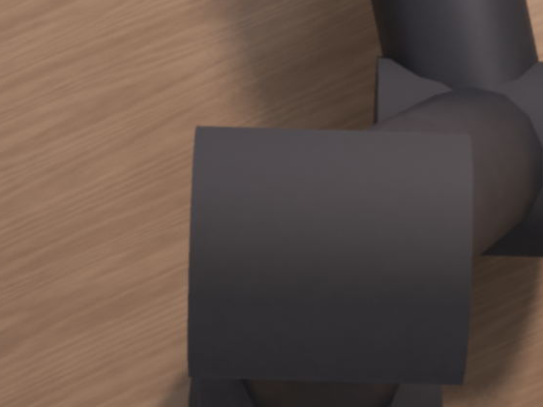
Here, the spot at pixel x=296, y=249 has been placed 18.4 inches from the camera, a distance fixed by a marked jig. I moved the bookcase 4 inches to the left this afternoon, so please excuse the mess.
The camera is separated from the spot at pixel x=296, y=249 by 18.4 inches.
